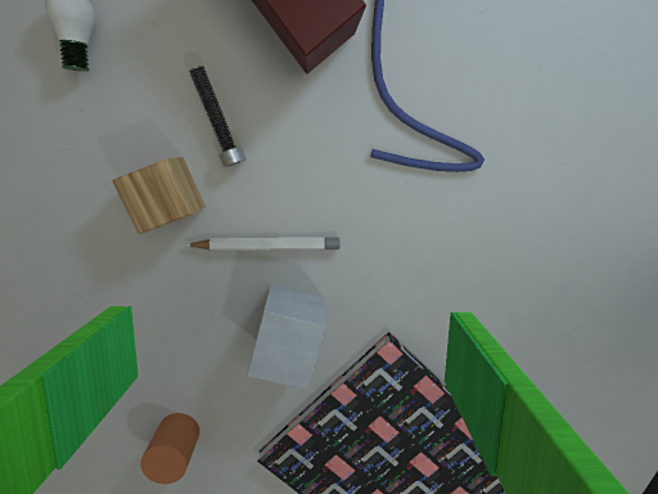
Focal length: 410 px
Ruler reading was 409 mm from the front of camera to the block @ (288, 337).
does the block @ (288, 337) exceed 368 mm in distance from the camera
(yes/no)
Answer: yes
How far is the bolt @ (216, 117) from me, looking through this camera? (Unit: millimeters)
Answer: 417
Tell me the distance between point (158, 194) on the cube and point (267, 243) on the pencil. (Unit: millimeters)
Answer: 122
